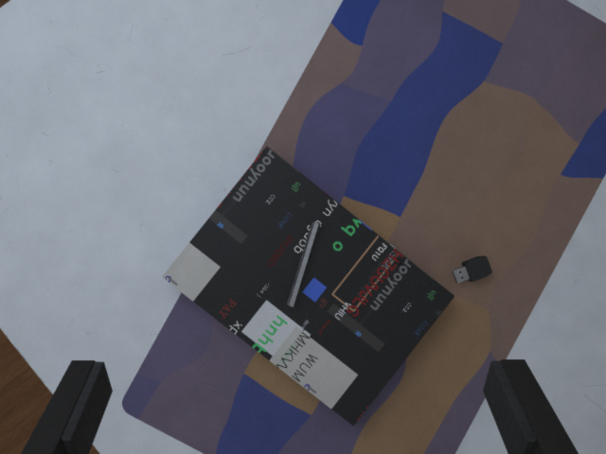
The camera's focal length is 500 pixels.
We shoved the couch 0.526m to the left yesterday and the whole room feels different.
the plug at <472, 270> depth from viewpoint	0.452m
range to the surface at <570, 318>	0.47m
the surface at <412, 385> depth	0.457m
